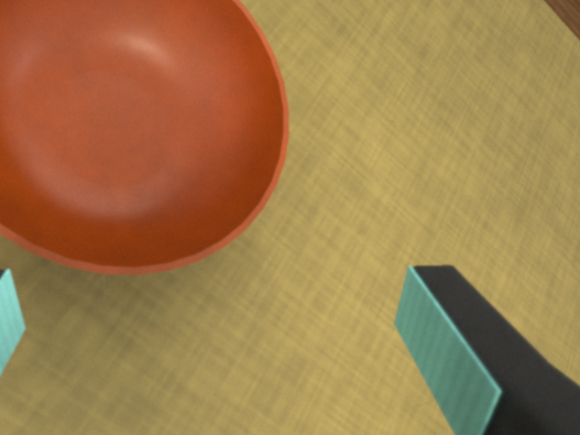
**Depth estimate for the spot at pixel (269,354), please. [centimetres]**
23.2

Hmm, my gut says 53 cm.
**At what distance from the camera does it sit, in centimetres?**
23.2

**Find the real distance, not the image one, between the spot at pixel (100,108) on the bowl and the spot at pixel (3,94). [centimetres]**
4.3

